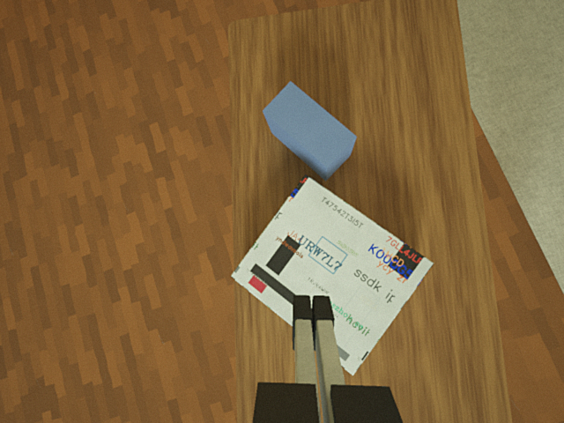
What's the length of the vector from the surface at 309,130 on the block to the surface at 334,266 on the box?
13 centimetres
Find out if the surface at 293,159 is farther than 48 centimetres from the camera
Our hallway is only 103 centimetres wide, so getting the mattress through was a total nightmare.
no
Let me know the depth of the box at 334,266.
27 centimetres
